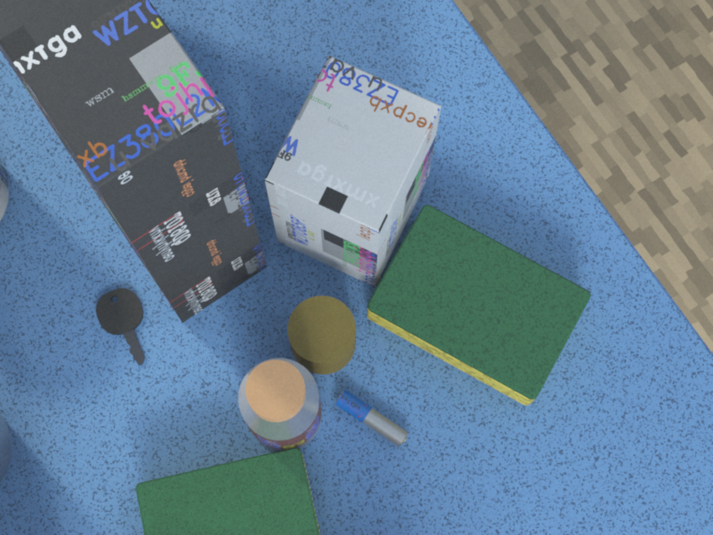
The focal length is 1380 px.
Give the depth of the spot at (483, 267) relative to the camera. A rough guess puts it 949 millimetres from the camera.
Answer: 781 millimetres
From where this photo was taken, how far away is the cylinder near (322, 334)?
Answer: 763 millimetres
